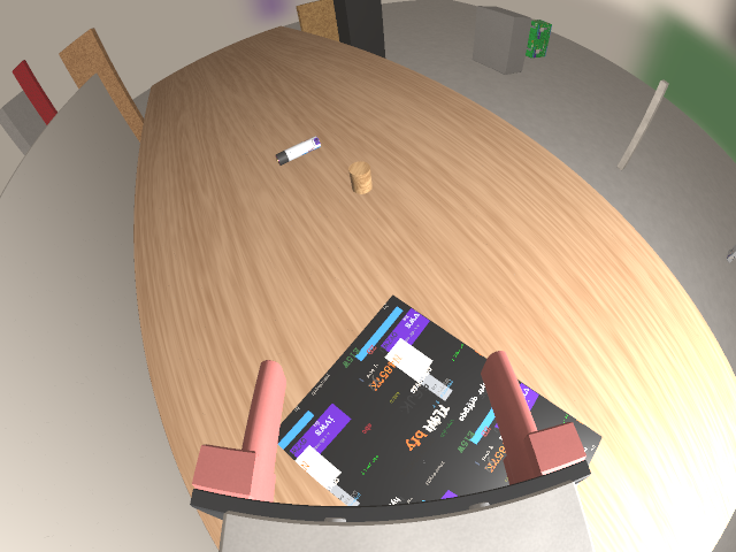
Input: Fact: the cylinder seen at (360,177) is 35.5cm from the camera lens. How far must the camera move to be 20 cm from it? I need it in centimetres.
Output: 15.5
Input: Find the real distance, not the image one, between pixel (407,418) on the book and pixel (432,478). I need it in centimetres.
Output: 5.7
